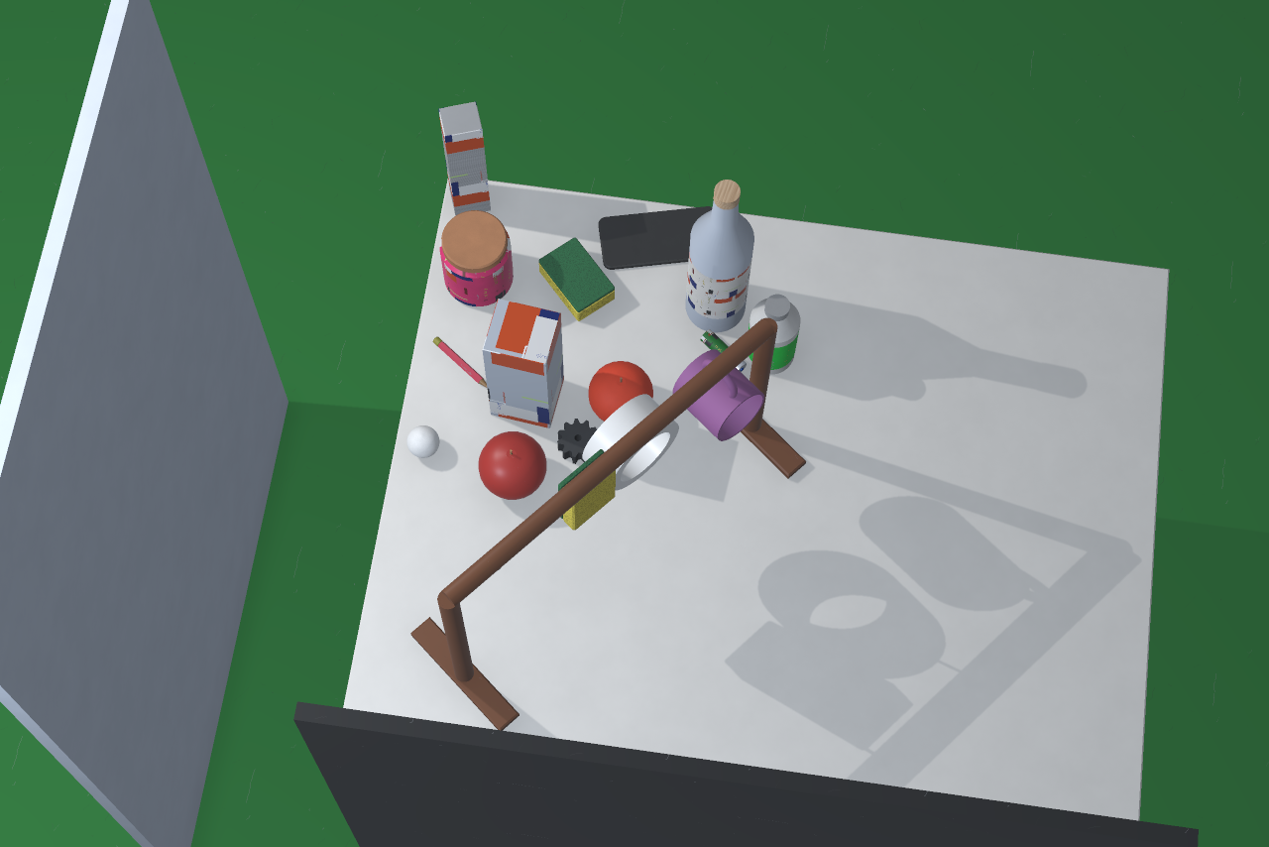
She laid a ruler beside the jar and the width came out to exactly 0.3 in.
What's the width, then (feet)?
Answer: It looks closer to 0.3 feet, so I'd double-check that 0.3 in.
